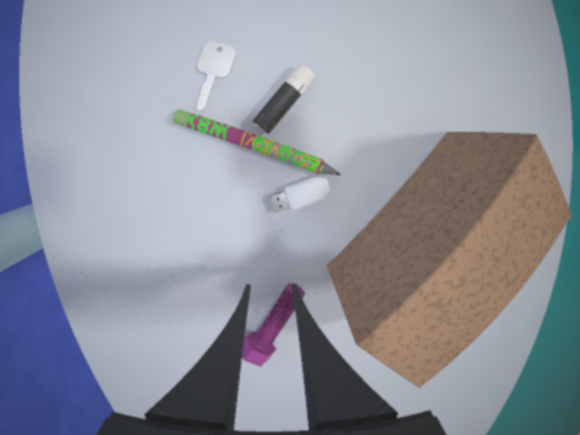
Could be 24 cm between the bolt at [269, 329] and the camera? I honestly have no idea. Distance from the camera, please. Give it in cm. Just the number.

21

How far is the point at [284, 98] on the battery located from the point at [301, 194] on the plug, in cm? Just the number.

6

